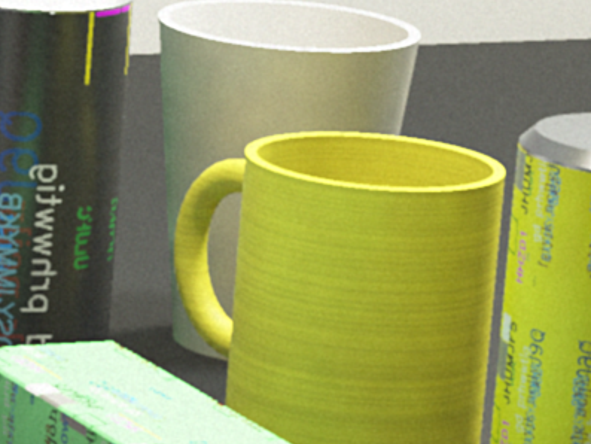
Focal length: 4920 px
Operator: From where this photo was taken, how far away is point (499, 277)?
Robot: 1.69 m
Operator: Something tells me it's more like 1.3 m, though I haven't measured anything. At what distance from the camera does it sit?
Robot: 1.69 m
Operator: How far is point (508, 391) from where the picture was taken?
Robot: 1.33 m
